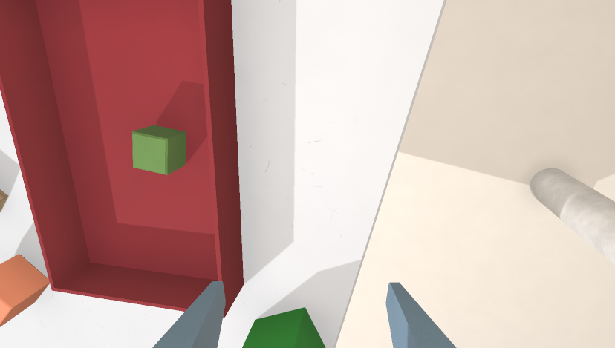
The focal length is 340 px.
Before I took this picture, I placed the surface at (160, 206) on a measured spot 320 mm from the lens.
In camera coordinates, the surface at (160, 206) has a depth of 320 mm.
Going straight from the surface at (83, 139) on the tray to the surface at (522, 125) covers 921 mm.
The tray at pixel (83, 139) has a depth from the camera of 312 mm.
